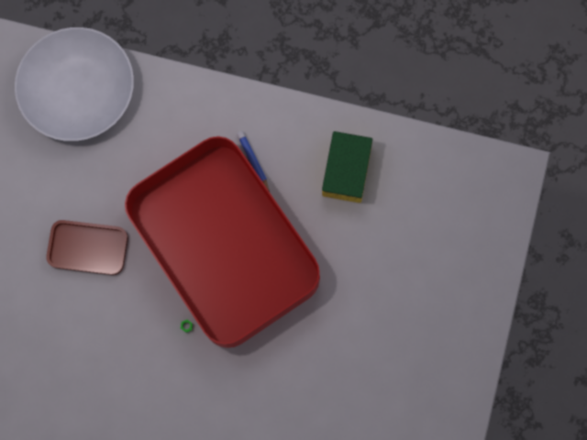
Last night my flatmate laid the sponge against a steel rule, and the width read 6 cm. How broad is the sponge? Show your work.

Physical span = 6.0 cm, as given
There's nothing to calculate: the width is 6.0 cm.
